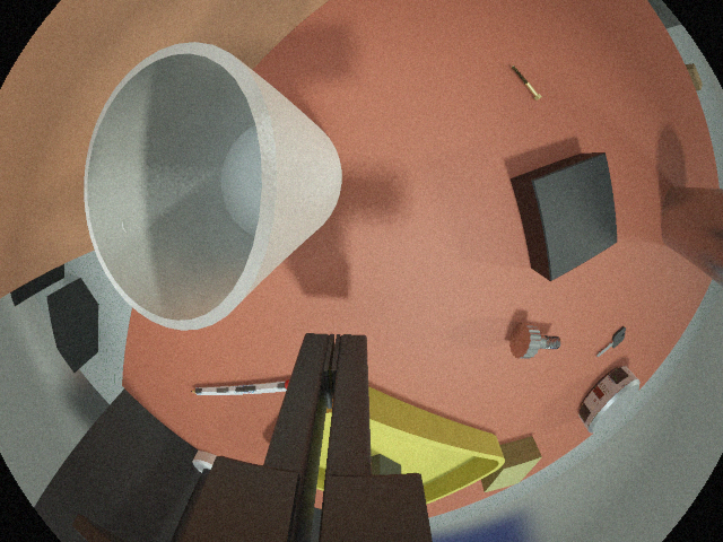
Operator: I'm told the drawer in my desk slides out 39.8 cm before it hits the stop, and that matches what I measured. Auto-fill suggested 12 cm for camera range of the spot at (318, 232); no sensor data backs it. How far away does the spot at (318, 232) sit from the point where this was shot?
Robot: Around 13.4 cm.
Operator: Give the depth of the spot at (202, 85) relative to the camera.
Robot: Looks like 5.2 cm.
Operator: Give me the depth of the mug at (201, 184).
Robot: It's roughly 10.5 cm from the lens.
